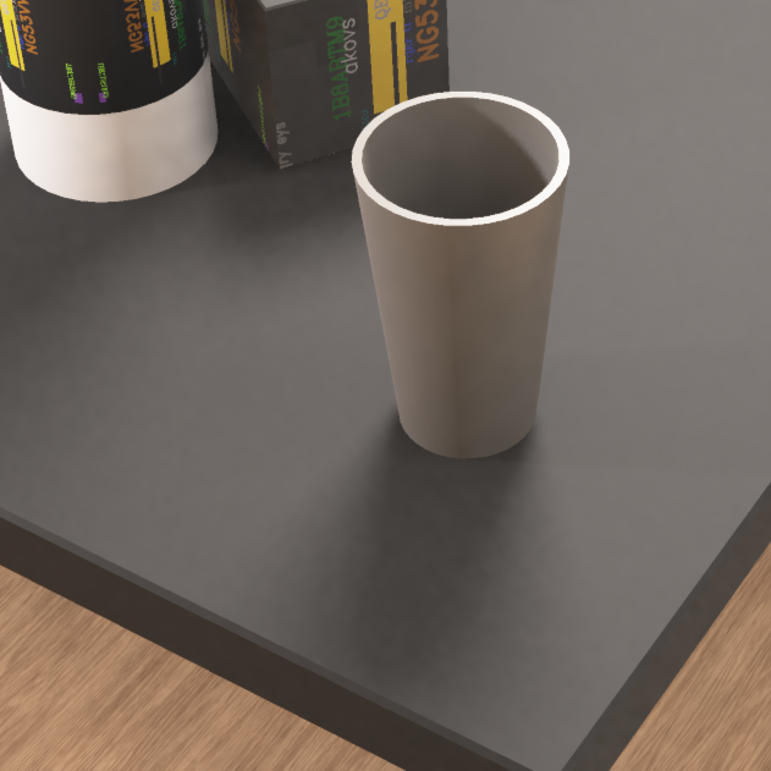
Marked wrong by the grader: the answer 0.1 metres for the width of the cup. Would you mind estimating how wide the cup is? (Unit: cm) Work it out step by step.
Distance from the camera ≈ 68.3 cm
Endpoints: (376, 290), (557, 256)
Size in the image = √((557 - 376)² + (290 - 256)²) = 184 px
Focal length ≈ 2240 px
Physical size = distance from the camera · size in the image / focal length = 68.3 · 184 / 2240 = 5.6 cm
